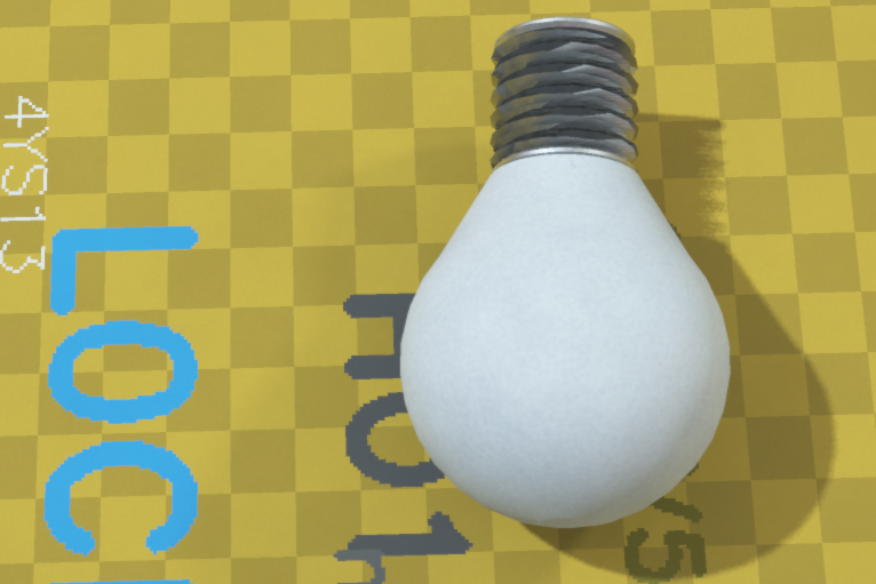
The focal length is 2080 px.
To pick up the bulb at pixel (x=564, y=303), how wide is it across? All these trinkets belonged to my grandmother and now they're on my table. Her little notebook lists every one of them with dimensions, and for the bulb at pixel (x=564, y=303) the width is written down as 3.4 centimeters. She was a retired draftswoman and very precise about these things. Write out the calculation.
Actual size ≈ 3.4 cm (from the question)
So the width is 3.4 cm.
